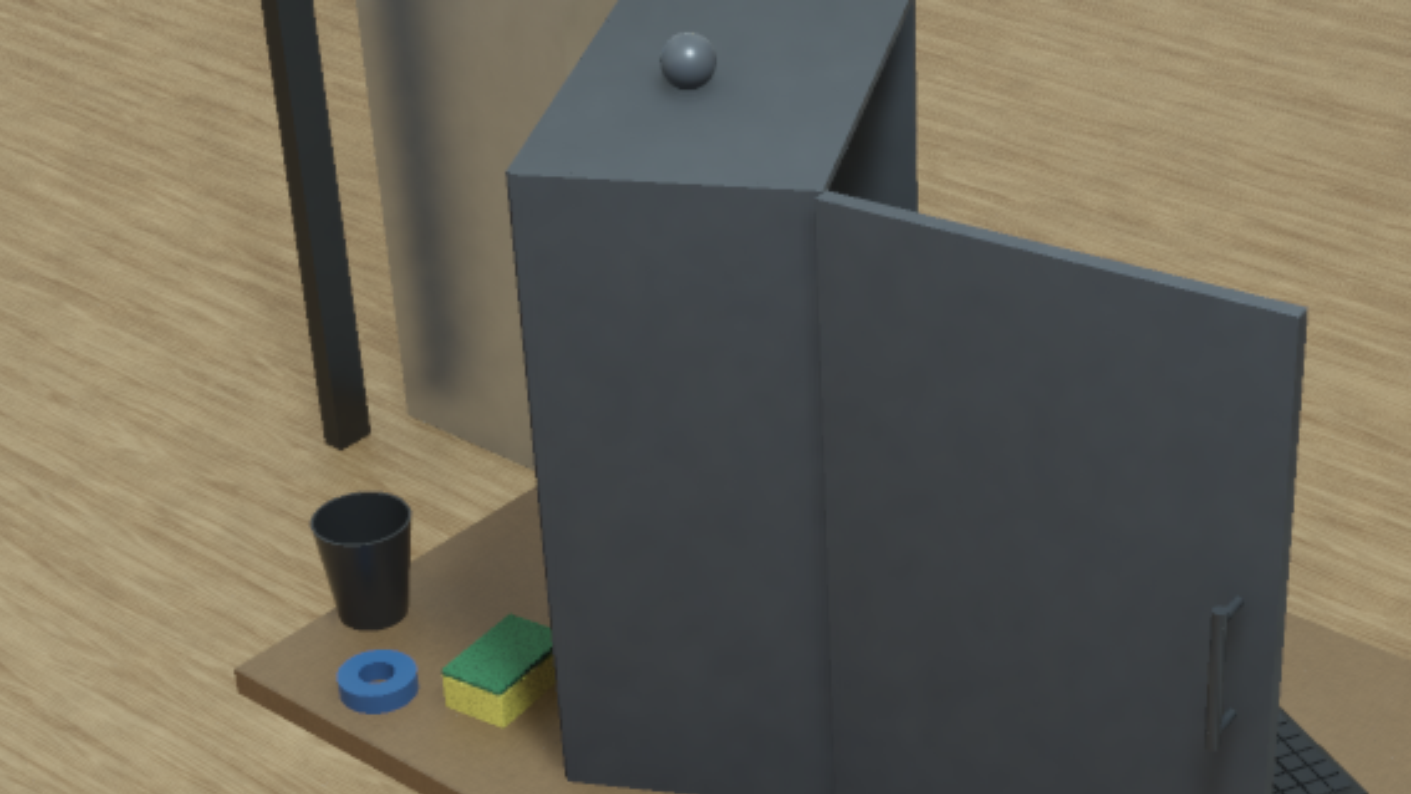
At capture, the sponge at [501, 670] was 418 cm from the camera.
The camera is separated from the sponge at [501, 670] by 418 cm.
